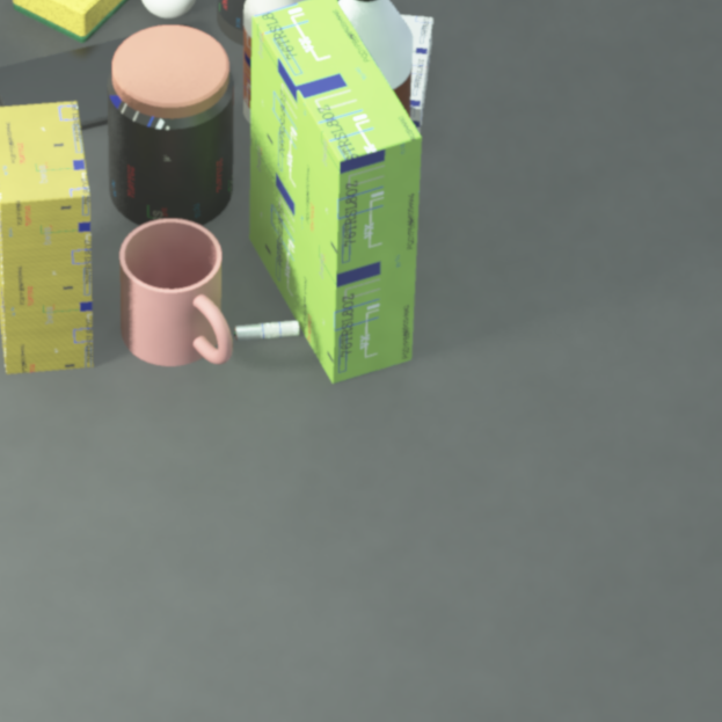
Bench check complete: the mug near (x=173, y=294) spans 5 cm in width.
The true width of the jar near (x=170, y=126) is 6 cm.
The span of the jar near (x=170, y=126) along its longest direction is 10 cm.
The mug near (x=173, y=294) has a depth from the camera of 272 cm.
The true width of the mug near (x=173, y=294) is 5 cm.
